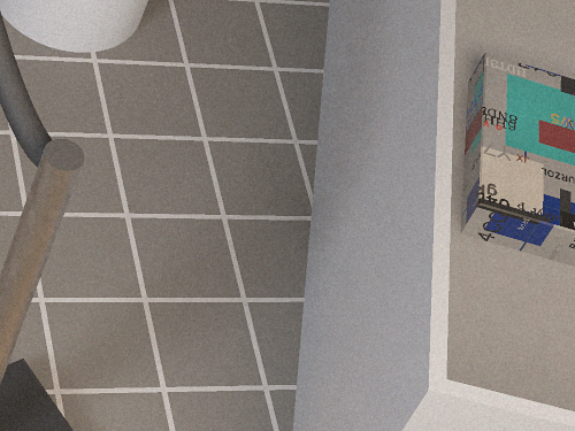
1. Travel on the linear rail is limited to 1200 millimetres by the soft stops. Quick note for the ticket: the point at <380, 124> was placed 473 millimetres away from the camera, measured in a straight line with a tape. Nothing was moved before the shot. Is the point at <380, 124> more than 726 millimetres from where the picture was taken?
no
